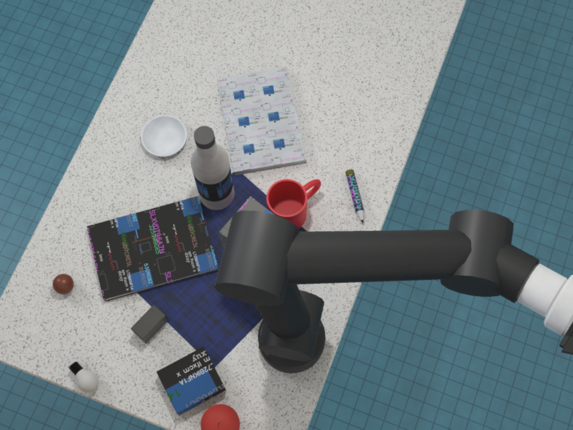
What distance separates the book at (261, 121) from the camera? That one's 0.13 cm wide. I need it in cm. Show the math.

0.13 cm can't be right, so I'll go by the picture.
True size ≈ 12.6 cm
Endpoints: (225, 126), (296, 114)
Size in pixels = √((296 − 225)² + (126 − 114)²) = 72 px
Focal length ≈ 860 px
Depth = focal length × true size / size in pixels = 860 × 12.6 / 72 = 150.5 cm
